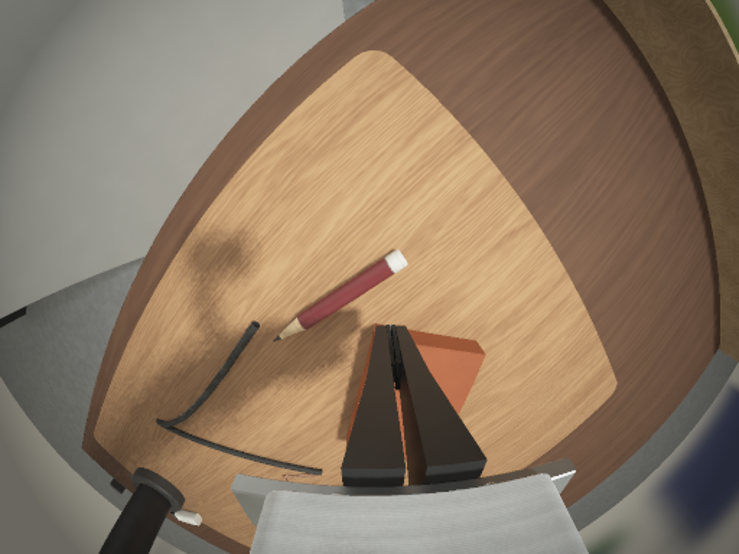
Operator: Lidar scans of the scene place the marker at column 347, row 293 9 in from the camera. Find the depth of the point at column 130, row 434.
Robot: approx. 12 in
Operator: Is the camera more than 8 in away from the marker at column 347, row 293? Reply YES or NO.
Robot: YES
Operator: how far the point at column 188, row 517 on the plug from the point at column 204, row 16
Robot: approx. 39 in
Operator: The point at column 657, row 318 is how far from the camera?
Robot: approx. 10 in
